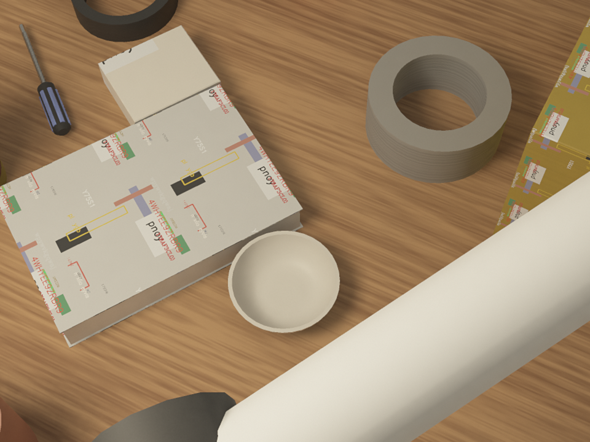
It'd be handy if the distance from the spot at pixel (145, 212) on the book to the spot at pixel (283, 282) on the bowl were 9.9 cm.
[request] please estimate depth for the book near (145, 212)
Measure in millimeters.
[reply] Approximately 711 millimetres.
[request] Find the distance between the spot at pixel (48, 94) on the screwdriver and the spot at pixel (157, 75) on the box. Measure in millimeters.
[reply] Approximately 96 millimetres.
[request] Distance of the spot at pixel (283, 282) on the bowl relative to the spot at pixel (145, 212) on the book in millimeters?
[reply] Approximately 120 millimetres.
